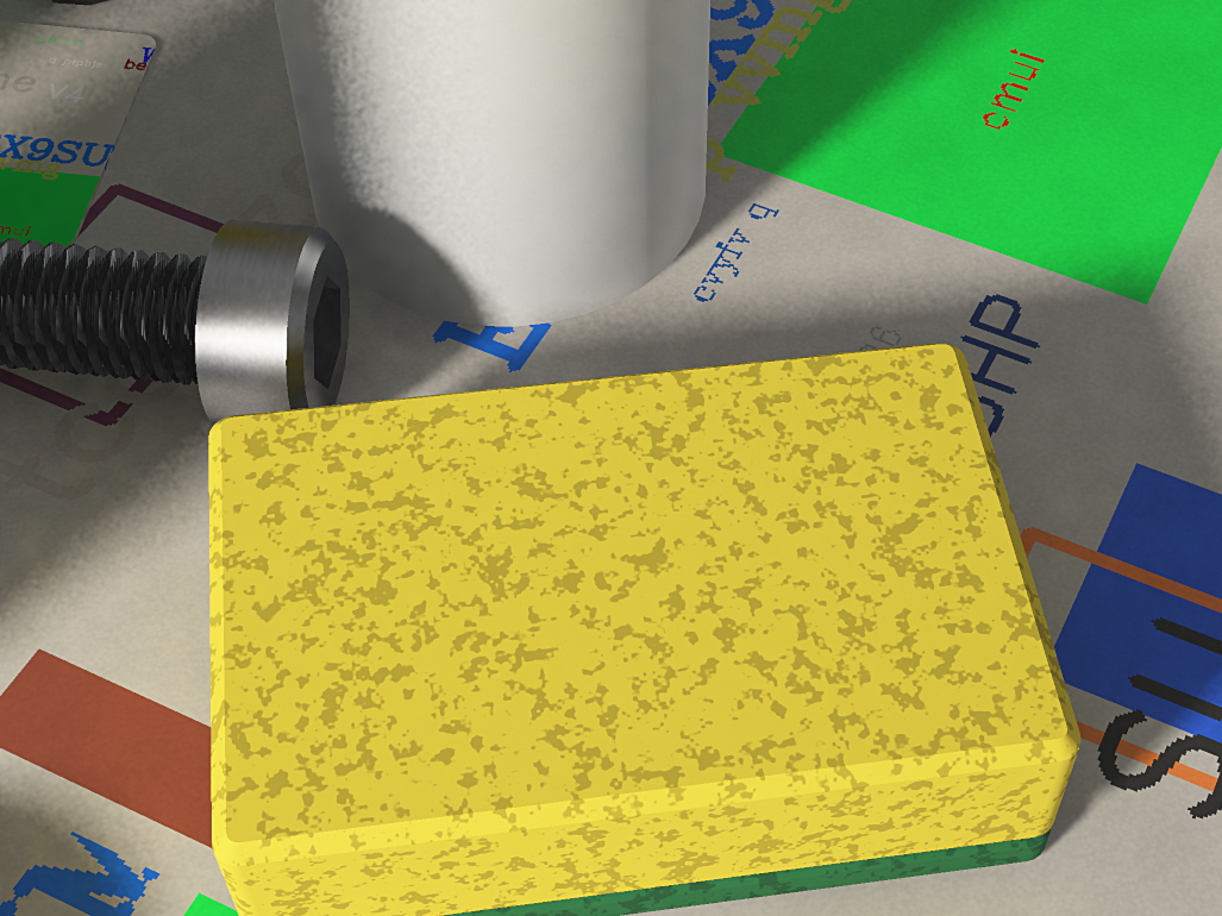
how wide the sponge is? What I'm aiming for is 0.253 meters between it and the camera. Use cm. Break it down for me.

Depth: about 26.2 cm
Edge pixels: (591, 378), (662, 909)
Apparent size = sqrt((662 - 591)^2 + (909 - 378)^2) = 536 px
Focal length: about 1970 px
Real size = depth * apparent size / focal length = 26.2 * 536 / 1970 = 7.1 cm
